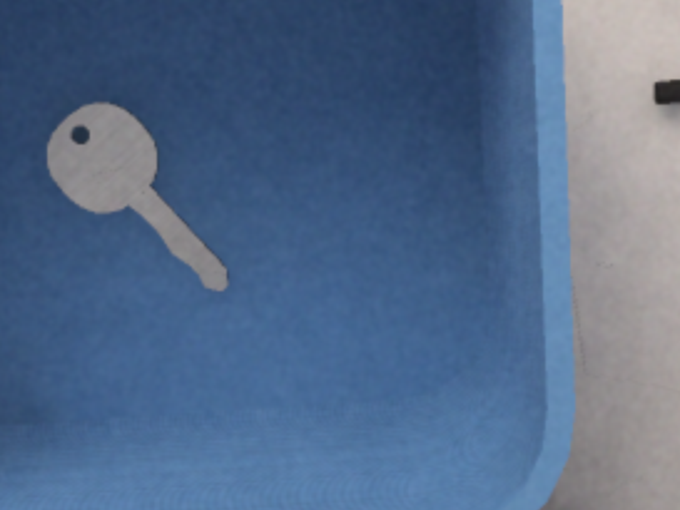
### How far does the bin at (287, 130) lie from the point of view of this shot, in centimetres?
That's 25.3 cm.

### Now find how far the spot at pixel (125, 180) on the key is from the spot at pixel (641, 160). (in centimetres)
Roughly 11 cm.

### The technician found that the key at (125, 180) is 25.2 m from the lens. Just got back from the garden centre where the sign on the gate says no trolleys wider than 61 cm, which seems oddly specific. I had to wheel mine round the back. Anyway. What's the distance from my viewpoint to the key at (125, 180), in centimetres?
Roughly 25.2 cm. The 25.2 m figure must have the wrong number or unit.

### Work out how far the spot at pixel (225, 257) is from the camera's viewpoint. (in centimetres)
It's about 25.8 cm away.

